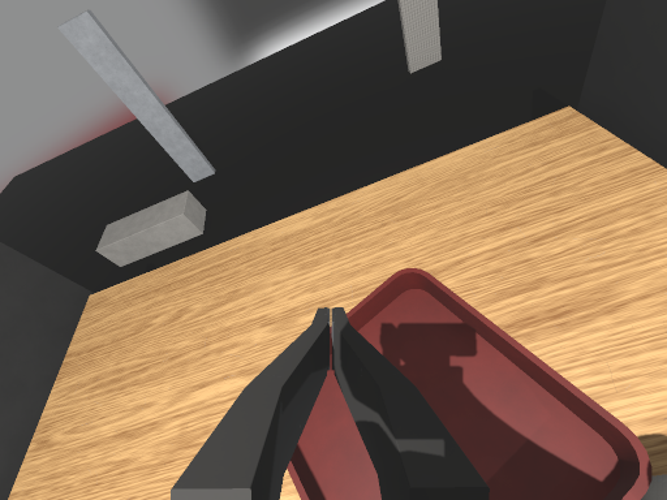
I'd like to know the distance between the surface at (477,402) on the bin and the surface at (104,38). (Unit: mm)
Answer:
2546 mm
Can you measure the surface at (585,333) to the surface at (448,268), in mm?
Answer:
186 mm
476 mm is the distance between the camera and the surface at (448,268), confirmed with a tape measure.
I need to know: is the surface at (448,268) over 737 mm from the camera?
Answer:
no
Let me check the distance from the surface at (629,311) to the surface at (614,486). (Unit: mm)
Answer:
186 mm
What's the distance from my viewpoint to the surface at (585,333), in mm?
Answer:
368 mm
